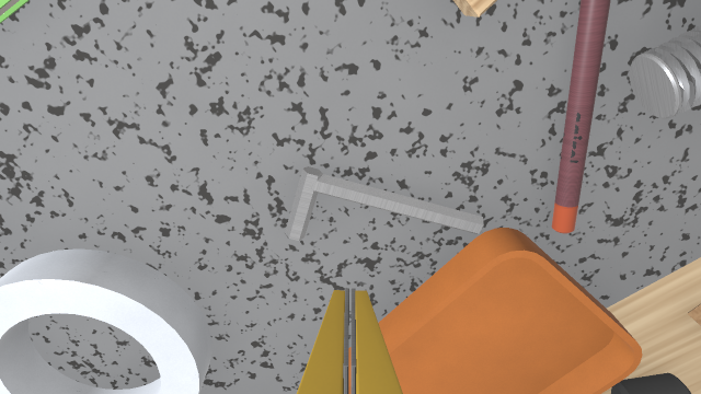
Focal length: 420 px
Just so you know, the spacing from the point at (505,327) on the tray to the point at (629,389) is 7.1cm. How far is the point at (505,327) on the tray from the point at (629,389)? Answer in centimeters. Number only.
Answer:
7.1
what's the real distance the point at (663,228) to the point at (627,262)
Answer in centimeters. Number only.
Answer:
1.9
